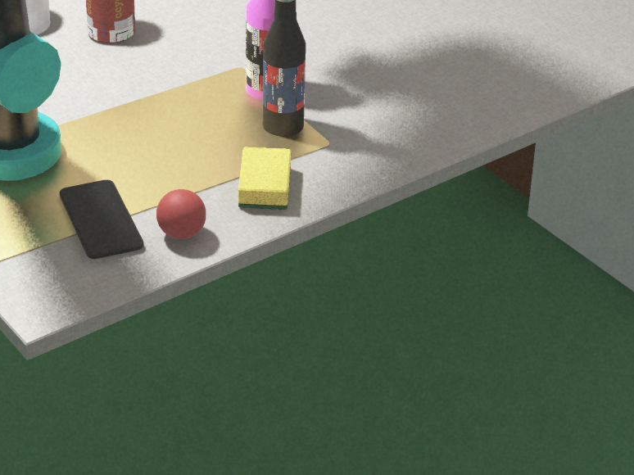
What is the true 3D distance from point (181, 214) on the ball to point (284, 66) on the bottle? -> 0.3 m.
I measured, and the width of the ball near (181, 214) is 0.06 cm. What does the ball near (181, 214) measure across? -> Roughly 0.06 m. The 0.06 cm figure must have the wrong number or unit.
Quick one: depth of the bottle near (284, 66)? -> 2.52 m.
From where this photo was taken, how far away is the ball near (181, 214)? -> 2.34 m.
